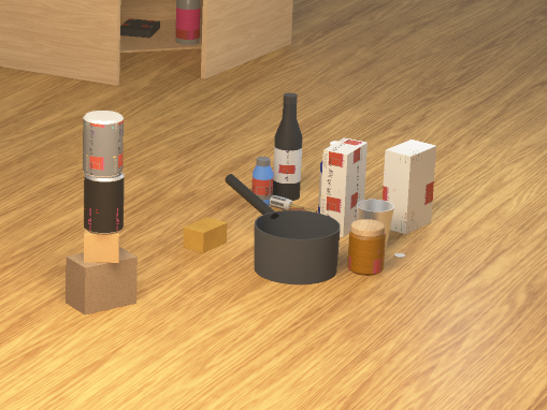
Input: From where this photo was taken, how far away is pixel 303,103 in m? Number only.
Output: 5.39
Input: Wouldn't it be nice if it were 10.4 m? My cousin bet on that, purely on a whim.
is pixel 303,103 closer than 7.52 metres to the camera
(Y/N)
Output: Y
